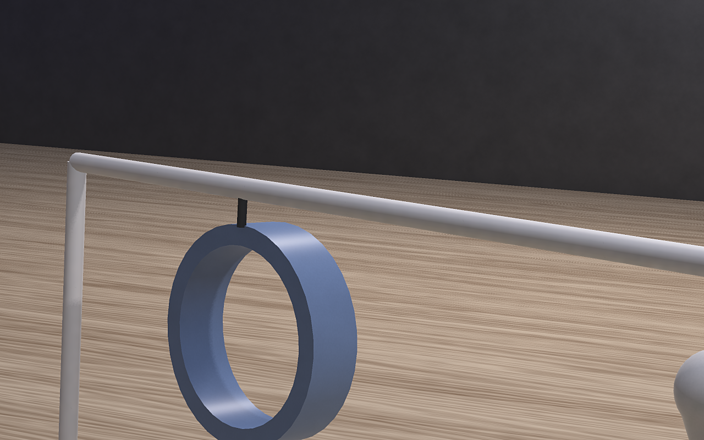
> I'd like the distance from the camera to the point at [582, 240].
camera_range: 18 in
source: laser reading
18 in from the camera.
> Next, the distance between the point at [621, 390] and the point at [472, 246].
It comes to 39.3 in.
